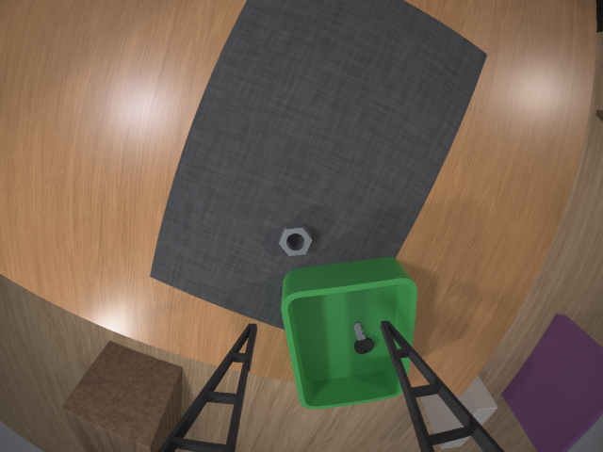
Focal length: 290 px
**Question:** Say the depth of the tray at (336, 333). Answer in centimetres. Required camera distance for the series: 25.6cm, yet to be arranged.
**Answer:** about 30.6 centimeters

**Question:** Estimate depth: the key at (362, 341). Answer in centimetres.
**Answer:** about 30.7 centimeters

